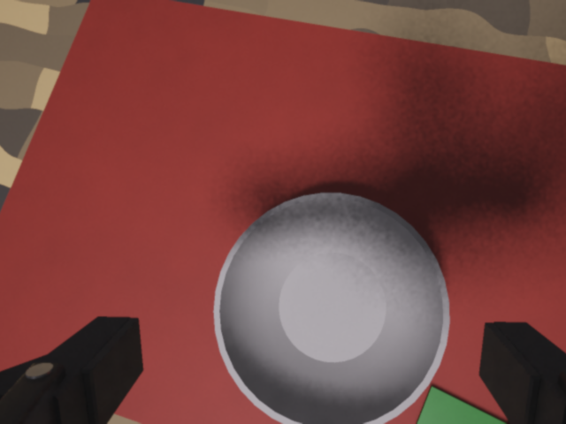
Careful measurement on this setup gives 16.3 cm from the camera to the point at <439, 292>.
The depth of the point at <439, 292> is 16.3 cm.
